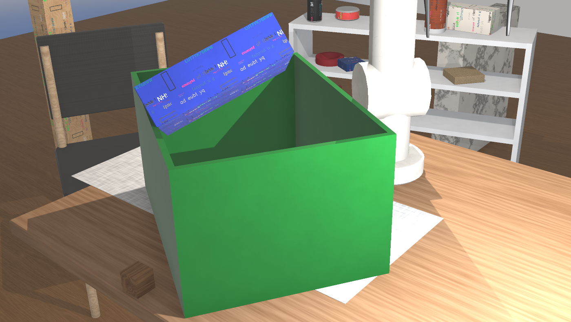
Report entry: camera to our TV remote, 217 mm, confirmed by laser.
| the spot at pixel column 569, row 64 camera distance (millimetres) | 4486 |
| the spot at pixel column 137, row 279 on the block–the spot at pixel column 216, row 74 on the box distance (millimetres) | 302 |
